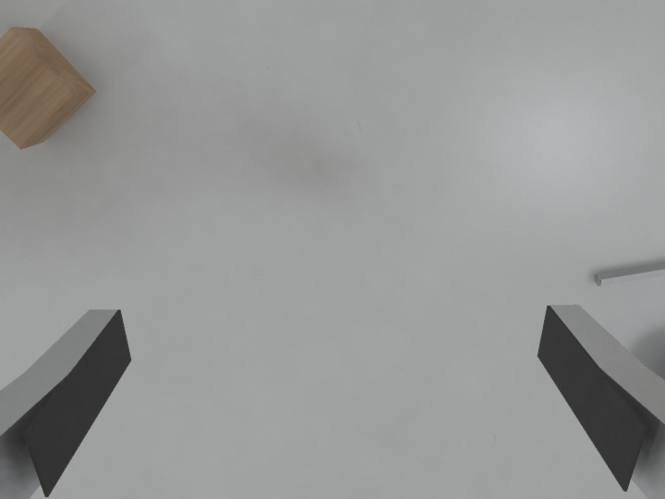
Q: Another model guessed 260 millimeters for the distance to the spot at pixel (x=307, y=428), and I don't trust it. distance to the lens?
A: It's 246 millimeters away.
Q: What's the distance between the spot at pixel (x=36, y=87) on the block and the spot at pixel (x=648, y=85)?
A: Somewhere around 222 millimeters.
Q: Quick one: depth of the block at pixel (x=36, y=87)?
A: The block at pixel (x=36, y=87) sits about 166 millimeters away.
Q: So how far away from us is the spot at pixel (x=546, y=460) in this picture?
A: The depth is 256 millimeters.
